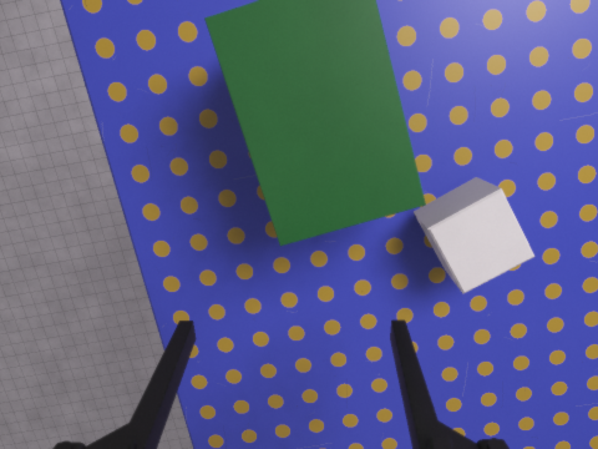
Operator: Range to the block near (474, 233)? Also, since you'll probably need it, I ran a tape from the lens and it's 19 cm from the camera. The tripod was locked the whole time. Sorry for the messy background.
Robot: 19 cm.
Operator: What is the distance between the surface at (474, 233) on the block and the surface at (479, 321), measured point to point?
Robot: 7.1 cm.
